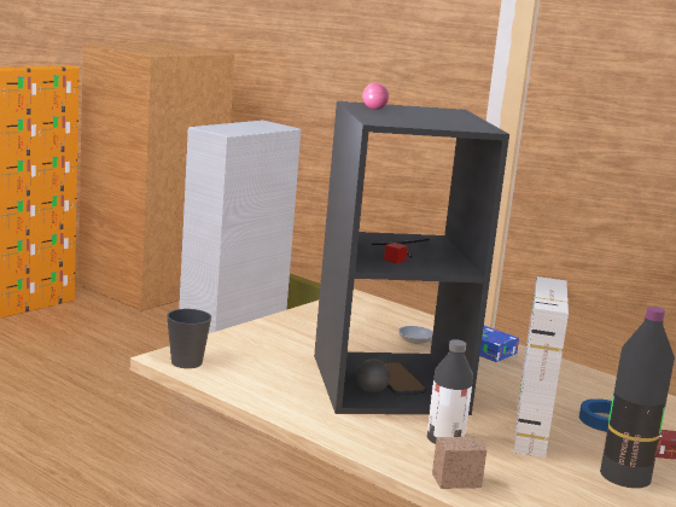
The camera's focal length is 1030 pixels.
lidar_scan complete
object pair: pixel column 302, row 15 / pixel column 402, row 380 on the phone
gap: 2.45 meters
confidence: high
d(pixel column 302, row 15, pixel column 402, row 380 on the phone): 2.45 meters.
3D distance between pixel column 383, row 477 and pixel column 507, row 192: 1.33 meters.
